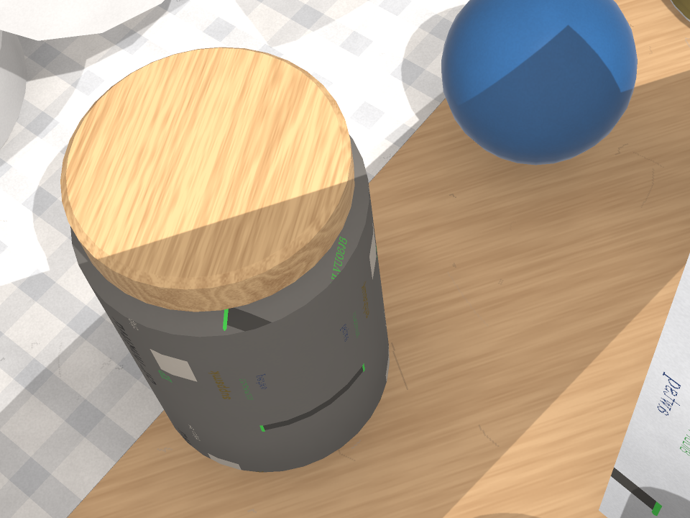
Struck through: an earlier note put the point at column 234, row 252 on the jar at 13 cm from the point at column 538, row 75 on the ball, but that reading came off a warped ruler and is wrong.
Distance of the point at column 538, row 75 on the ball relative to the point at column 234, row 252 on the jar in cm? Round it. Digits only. 14
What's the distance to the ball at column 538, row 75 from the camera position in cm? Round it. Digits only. 35
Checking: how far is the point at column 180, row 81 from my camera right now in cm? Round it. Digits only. 28
